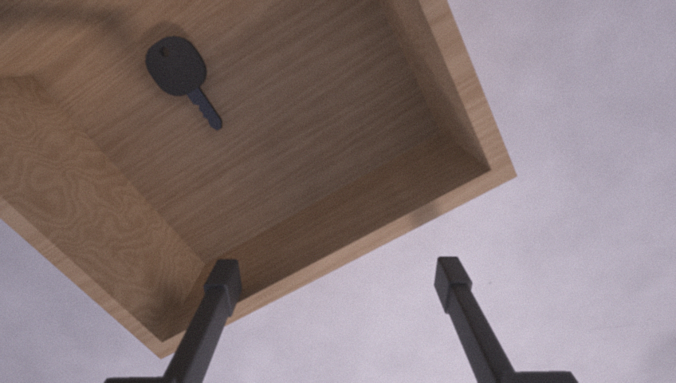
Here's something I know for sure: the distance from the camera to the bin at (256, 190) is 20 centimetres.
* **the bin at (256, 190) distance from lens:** 20 centimetres
